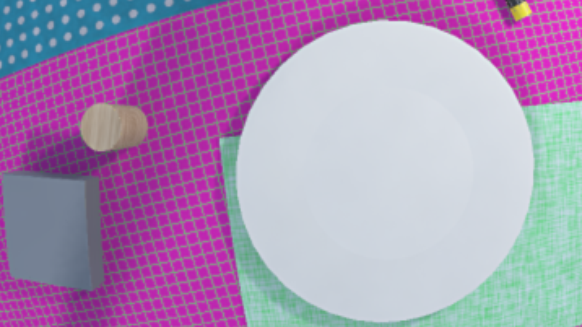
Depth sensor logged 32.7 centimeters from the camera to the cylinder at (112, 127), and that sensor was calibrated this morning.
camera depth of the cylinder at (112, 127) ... 32.7 centimeters
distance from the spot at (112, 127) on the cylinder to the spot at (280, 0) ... 18 centimeters
